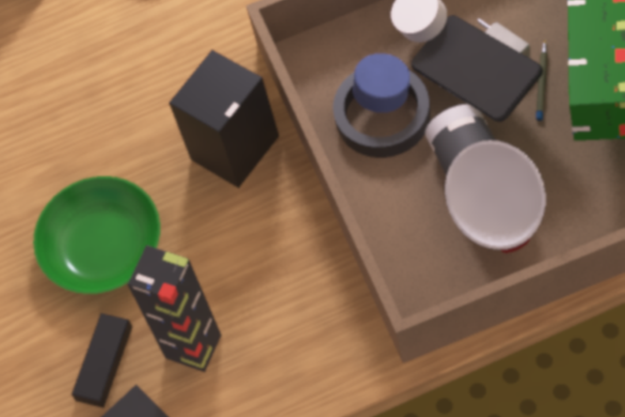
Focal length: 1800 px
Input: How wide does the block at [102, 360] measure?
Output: 0.03 m.
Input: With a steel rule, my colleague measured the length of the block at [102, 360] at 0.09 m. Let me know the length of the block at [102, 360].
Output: 0.09 m.
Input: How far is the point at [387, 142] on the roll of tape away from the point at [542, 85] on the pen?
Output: 0.17 m.
